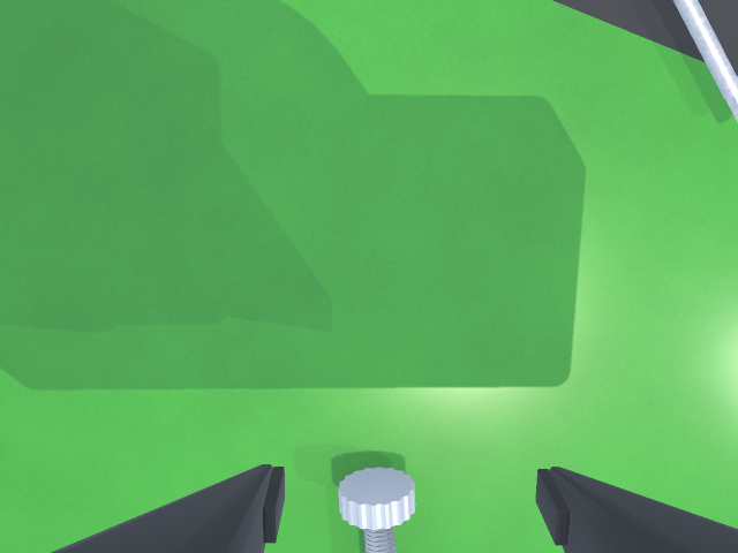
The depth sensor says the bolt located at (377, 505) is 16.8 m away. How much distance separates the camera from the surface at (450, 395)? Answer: Roughly 18.3 cm.
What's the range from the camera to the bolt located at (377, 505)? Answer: 16.8 m can't be right. It looks like about 16.8 cm.
